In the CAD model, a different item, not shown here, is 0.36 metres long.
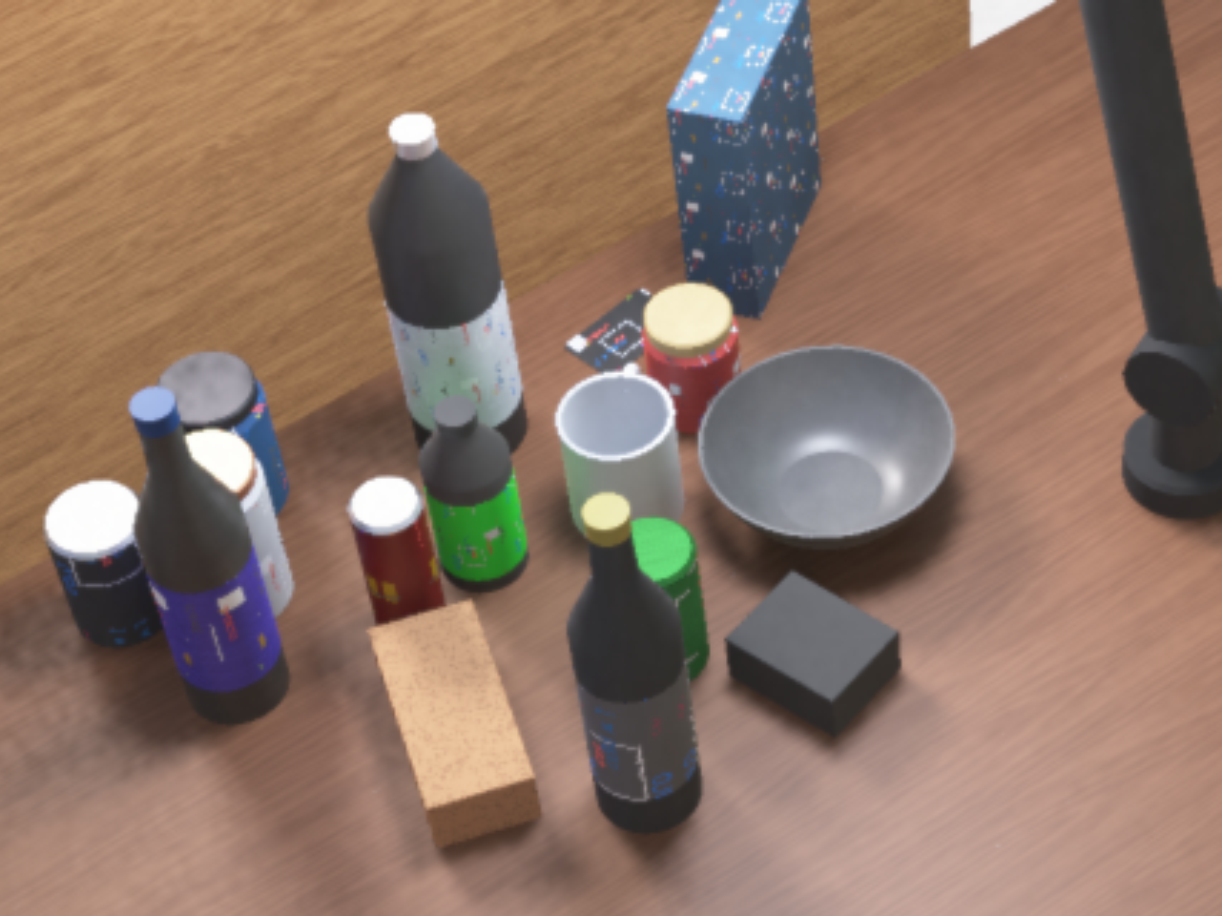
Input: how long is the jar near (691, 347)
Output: around 0.1 metres
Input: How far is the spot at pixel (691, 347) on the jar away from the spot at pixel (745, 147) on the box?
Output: around 0.16 metres
